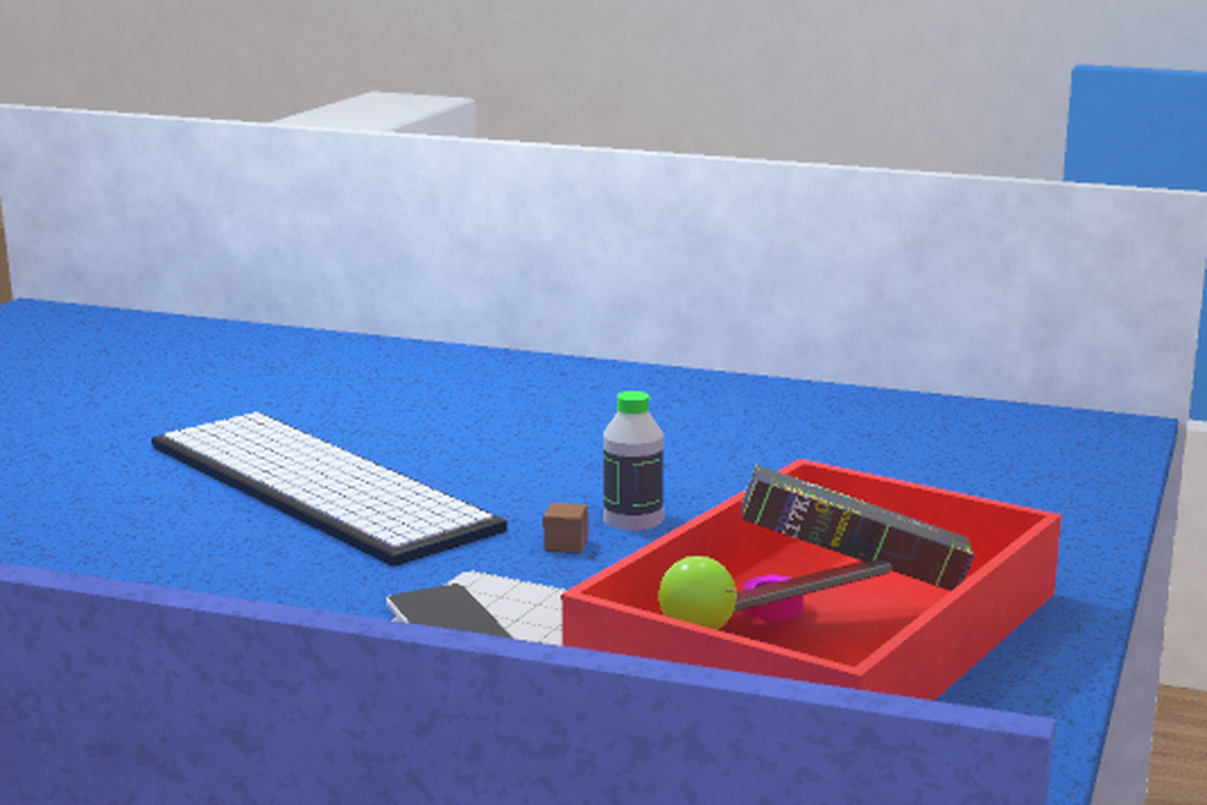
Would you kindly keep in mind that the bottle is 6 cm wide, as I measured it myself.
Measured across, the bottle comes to 6 cm.
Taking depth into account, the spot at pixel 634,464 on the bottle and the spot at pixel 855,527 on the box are 31 cm apart.
